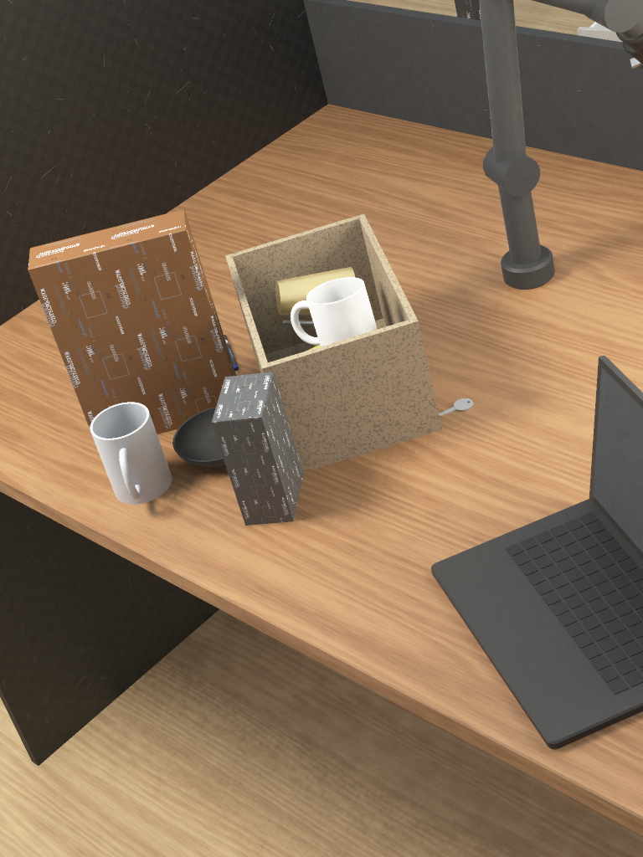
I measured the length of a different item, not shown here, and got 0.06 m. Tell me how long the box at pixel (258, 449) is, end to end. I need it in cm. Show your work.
Depth ≈ 195.2 cm
Edges: (236, 376), (279, 522)
Apparent size = √((279 - 236)² + (522 - 376)²) = 152 px
Focal length ≈ 1590 px
Physical size = depth · apparent size / focal length = 195.2 · 152 / 1590 = 18.7 cm
